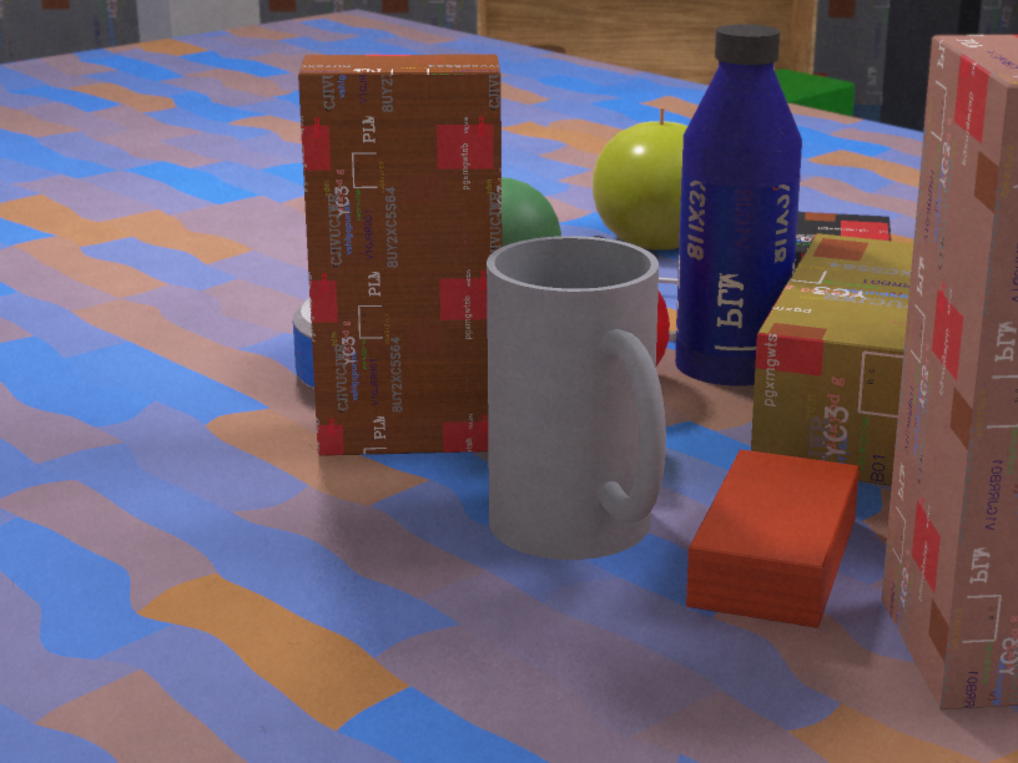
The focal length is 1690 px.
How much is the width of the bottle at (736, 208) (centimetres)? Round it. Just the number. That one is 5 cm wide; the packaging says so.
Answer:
5
